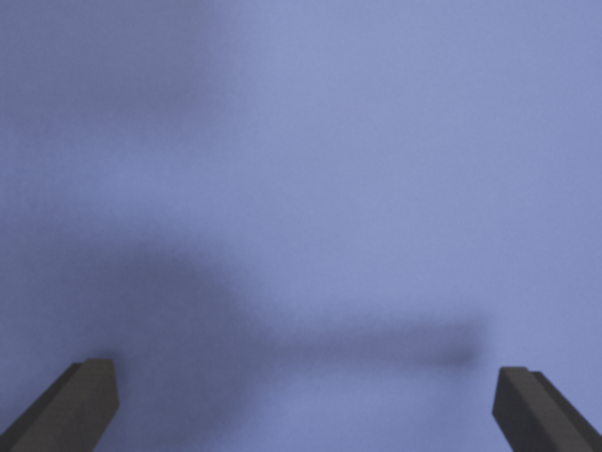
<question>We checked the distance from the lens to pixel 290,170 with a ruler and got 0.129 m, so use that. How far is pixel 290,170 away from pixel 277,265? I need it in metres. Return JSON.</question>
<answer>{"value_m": 0.03}</answer>
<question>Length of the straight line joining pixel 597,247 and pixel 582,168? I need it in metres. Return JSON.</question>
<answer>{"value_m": 0.029}</answer>
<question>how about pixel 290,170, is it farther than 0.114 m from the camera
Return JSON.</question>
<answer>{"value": true}</answer>
